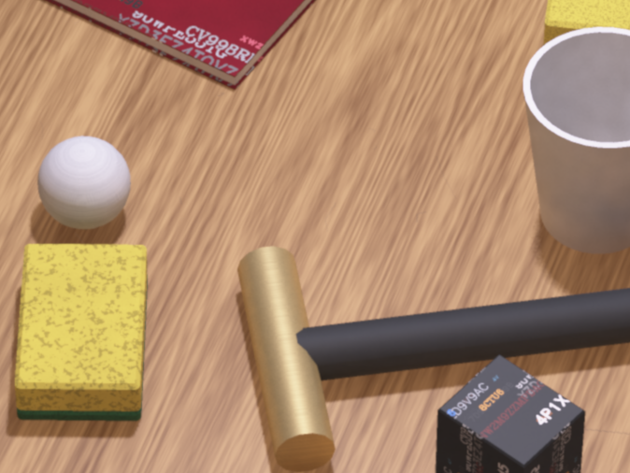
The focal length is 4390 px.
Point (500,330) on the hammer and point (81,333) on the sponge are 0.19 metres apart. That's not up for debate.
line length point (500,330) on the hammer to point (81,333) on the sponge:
0.19 metres
